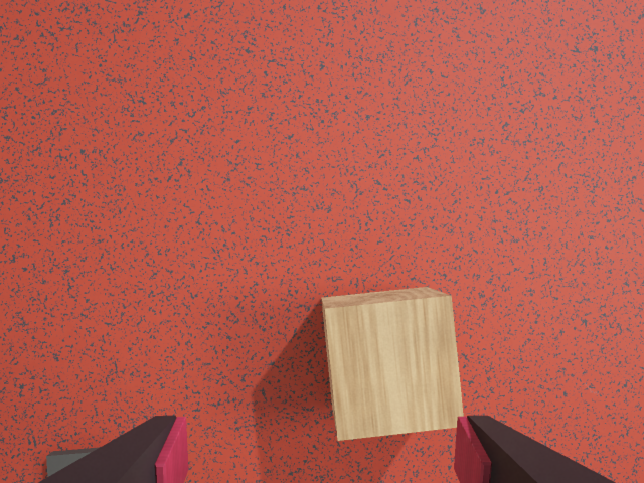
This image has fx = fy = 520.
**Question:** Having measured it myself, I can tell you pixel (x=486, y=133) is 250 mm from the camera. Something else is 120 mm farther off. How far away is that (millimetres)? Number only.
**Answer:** 370

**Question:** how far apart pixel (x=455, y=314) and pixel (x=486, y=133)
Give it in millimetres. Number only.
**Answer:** 88

